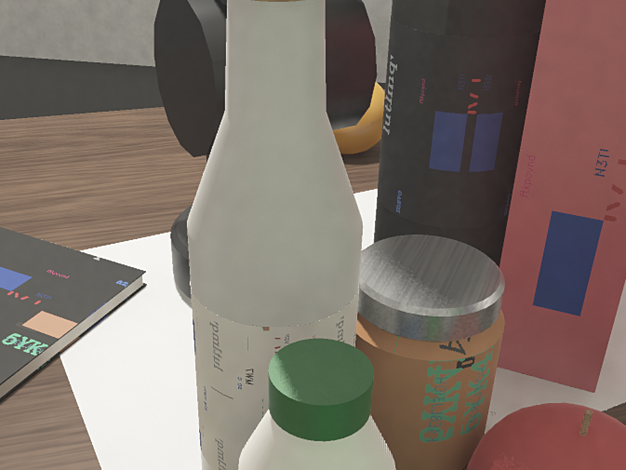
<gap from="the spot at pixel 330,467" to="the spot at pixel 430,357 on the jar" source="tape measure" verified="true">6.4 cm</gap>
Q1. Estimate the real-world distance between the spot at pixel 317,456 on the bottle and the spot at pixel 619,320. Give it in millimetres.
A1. ~239 mm.

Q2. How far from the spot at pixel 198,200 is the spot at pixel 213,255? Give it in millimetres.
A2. ~16 mm.

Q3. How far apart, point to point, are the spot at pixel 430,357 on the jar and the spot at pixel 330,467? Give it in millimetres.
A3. 64 mm.

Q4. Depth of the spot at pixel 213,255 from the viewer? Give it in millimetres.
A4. ~190 mm.

